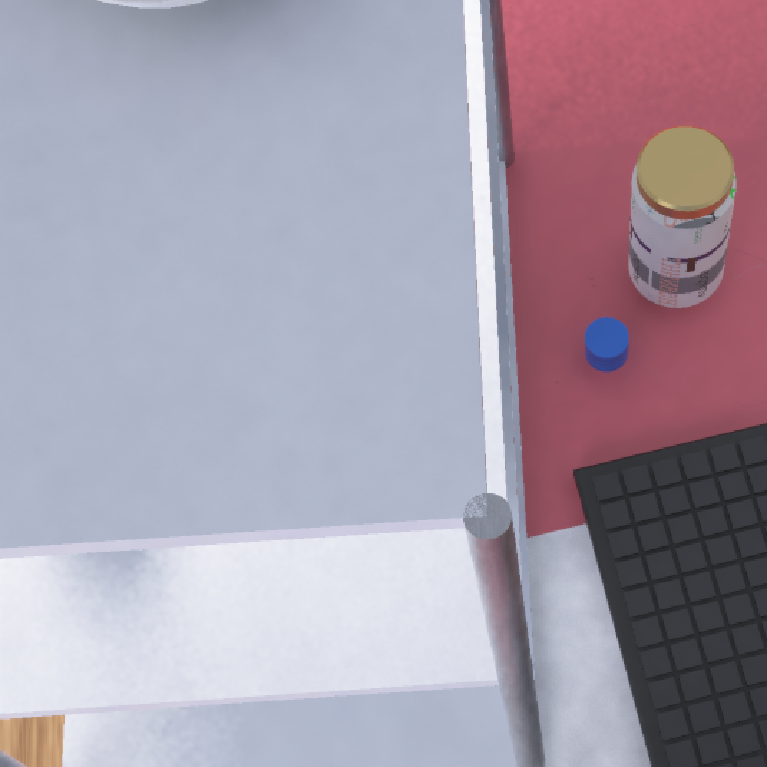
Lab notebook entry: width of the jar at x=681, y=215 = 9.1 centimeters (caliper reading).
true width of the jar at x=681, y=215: 9.1 centimeters
